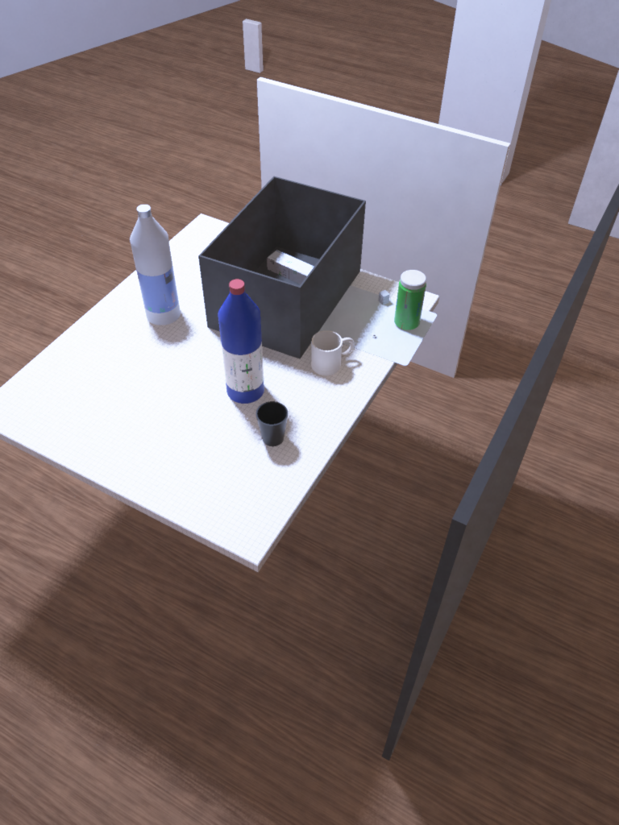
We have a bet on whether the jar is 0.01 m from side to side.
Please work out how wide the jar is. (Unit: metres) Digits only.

0.06

